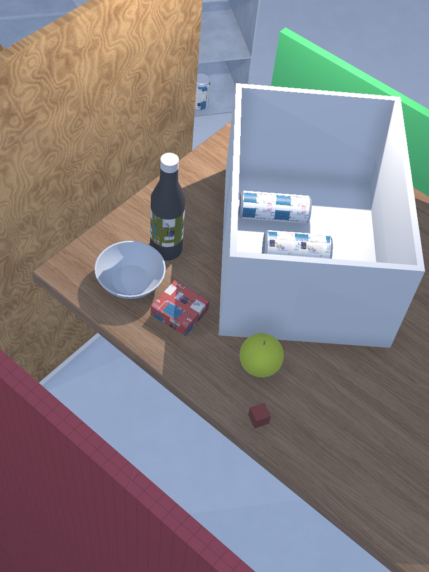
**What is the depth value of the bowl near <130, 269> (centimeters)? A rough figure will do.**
Approximately 150 centimetres

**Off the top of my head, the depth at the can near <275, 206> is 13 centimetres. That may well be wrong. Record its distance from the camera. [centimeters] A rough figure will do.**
Approximately 155 centimetres

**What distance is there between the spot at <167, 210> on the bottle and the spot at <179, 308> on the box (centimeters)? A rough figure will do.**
Approximately 17 centimetres

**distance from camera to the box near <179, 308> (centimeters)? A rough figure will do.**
Approximately 143 centimetres

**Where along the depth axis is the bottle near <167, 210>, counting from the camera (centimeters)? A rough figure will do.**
Approximately 141 centimetres

